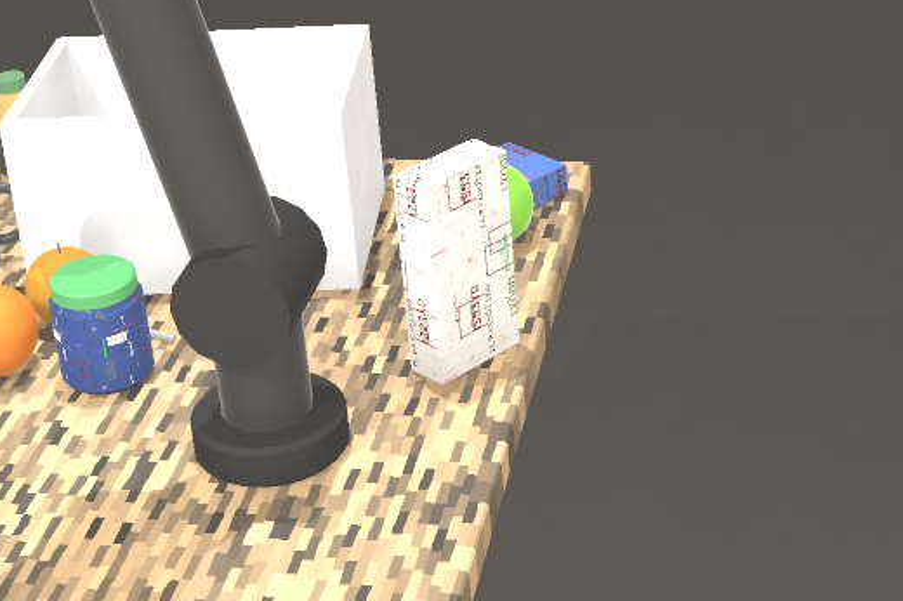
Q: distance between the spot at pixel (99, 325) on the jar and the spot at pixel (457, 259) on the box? 0.29 m
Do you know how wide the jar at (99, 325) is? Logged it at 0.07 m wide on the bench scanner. 0.07 m
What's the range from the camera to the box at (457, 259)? 1.51 m
